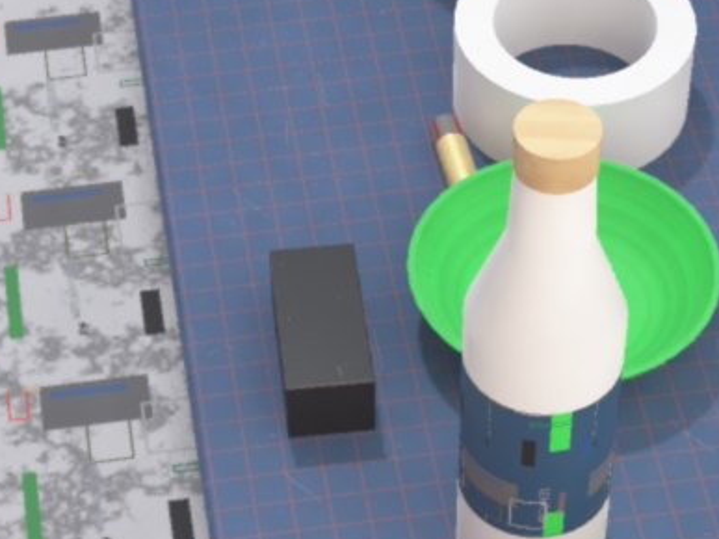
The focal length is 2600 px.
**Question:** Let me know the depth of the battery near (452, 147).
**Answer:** 118.6 centimeters

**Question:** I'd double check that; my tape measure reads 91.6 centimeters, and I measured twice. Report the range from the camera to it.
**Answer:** 91.6 centimeters

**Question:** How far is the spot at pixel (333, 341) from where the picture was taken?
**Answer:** 83.6 centimeters

